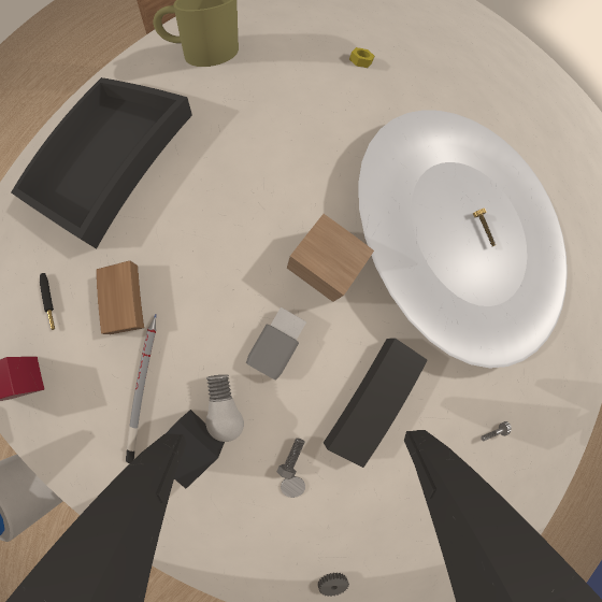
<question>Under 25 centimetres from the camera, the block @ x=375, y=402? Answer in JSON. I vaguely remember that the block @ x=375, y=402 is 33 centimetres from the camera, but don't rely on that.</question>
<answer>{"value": true}</answer>
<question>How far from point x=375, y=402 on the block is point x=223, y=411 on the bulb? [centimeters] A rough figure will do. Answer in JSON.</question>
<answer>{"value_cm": 11}</answer>
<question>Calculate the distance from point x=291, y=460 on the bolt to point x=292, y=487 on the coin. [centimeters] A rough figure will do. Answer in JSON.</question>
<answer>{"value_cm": 3}</answer>
